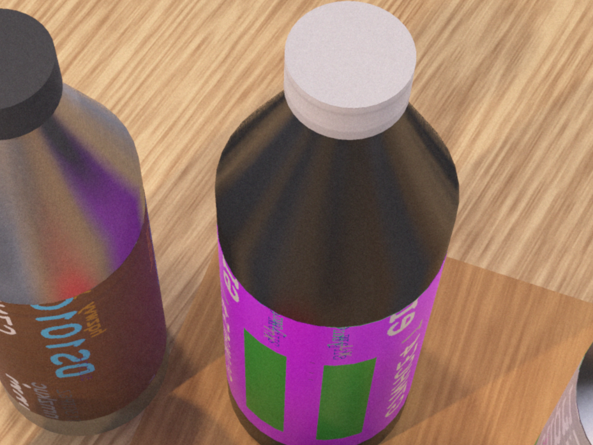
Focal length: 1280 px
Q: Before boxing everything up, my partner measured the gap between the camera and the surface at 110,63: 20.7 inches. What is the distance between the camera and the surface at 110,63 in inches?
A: From what you told me, 20.7 inches.
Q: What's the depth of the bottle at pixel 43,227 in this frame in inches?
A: It's 13 inches away.
